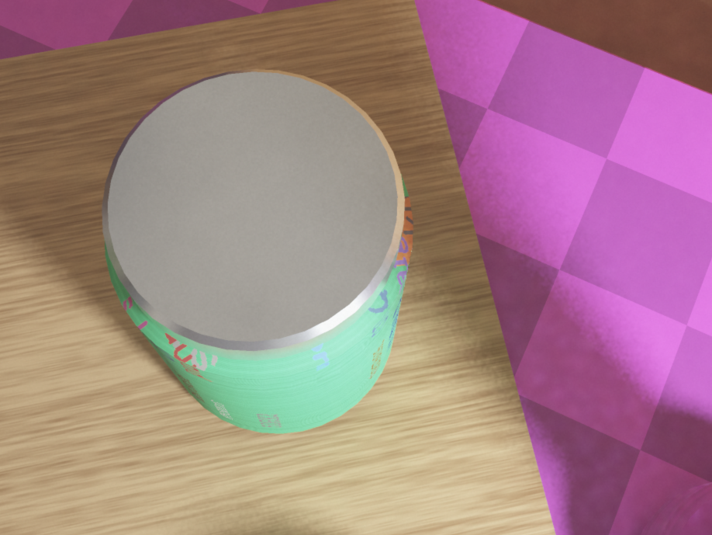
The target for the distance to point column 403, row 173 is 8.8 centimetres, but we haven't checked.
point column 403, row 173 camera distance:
40.1 centimetres
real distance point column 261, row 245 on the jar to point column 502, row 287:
15.5 centimetres
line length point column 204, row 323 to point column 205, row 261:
1.7 centimetres
